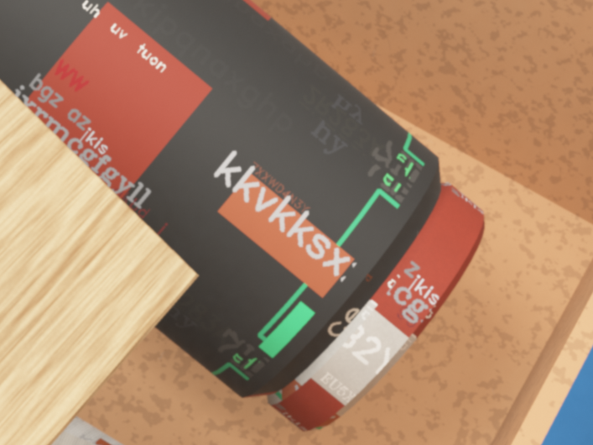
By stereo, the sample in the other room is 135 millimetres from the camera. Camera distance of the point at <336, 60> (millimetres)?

525

